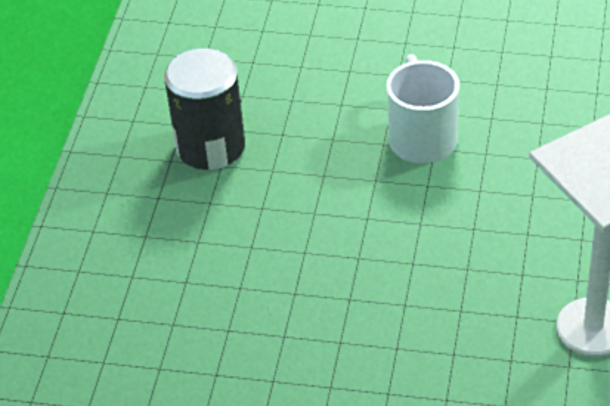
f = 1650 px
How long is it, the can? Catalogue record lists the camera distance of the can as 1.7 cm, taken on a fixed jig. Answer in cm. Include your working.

1.7 cm can't be right, so I'll go by the picture.
Distance from the camera ~ 170.1 cm
Endpoints: (197, 49), (211, 169)
Apparent size = sqrt((211 - 197)**2 + (169 - 49)**2) = 121 px
Actual size = distance from the camera * apparent size / focal length = 170.1 * 121 / 1650 = 12.5 cm
